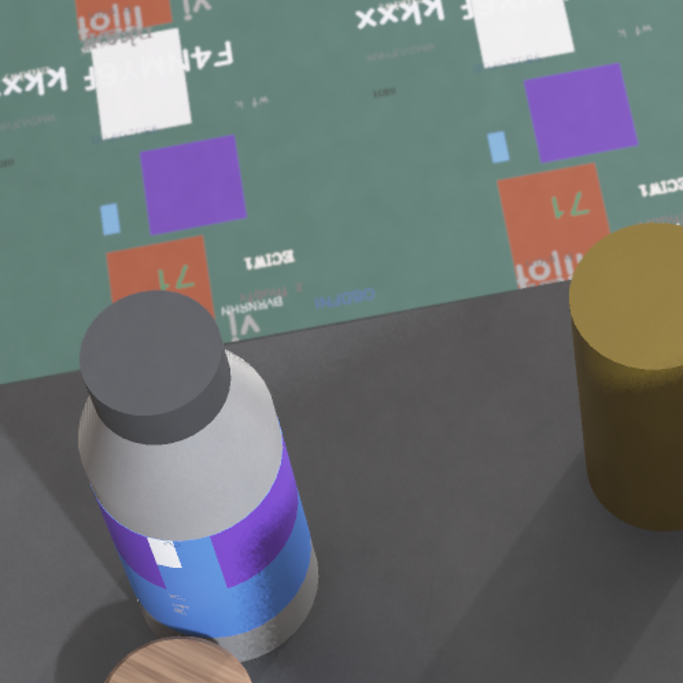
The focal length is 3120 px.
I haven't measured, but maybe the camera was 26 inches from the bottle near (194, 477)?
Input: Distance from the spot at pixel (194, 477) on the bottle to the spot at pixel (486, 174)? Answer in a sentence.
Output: The direct distance between the spot at pixel (194, 477) on the bottle and the spot at pixel (486, 174) works out to 43.4 inches.
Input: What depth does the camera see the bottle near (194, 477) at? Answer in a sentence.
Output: Measured from the camera, the bottle near (194, 477) is 25.9 inches away.
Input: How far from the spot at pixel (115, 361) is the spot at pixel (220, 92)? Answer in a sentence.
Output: As the crow flies, the spot at pixel (220, 92) to the spot at pixel (115, 361) is 45.7 inches.
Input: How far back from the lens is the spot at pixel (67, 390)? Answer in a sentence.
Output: The camera sees the spot at pixel (67, 390) at a depth of 30.4 inches.
